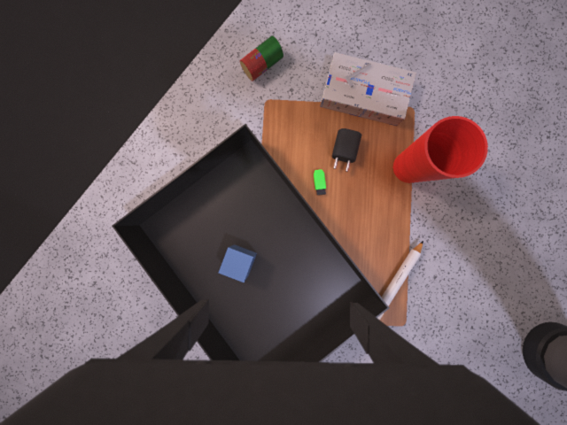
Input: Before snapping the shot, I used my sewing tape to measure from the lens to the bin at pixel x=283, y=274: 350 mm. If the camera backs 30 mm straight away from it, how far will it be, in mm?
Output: 380 mm
